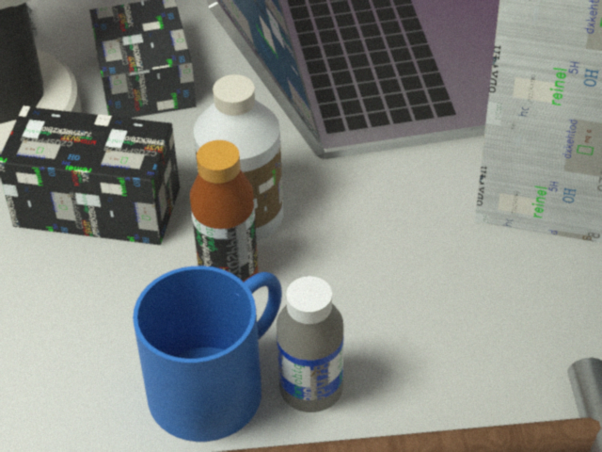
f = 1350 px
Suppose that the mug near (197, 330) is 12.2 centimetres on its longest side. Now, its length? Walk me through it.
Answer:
Actual span ≈ 12.2 cm (as stated)
There's nothing to calculate: the length is 12.2 cm.
